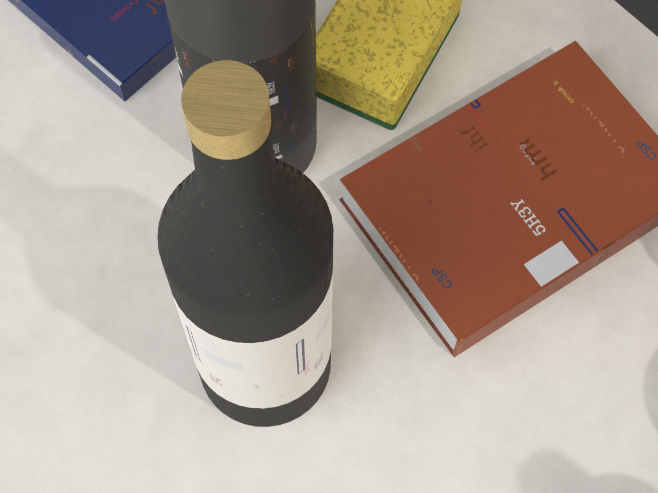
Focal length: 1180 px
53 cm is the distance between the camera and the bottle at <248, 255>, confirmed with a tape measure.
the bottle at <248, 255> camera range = 53 cm.
